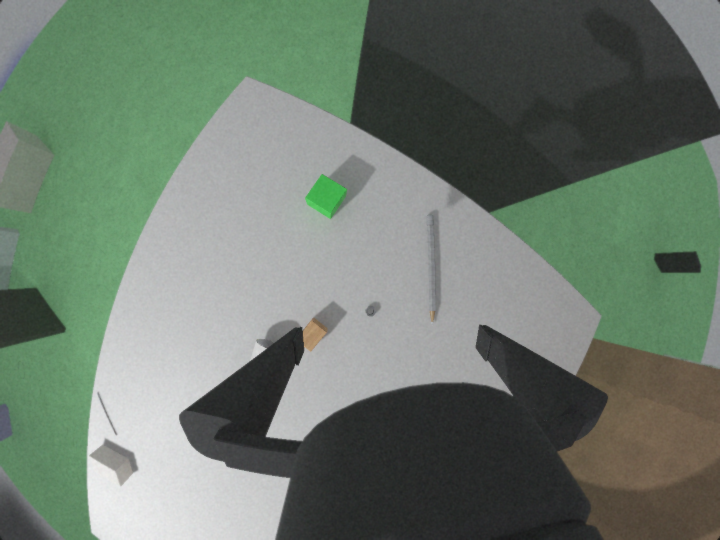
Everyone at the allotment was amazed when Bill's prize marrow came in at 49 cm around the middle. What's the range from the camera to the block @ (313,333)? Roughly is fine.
26 cm
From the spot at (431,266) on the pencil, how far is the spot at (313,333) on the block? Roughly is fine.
14 cm
